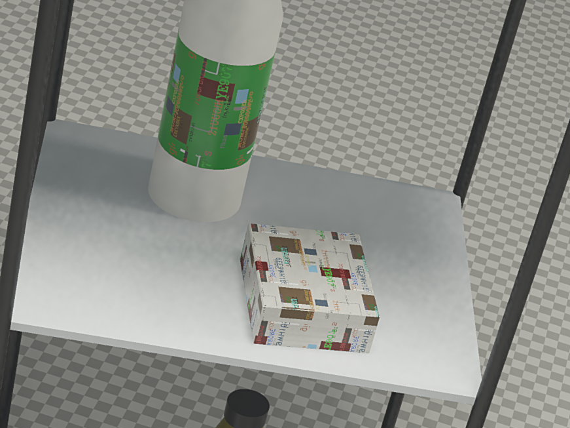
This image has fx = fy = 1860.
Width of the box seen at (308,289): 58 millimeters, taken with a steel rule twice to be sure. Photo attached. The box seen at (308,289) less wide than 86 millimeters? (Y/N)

Y

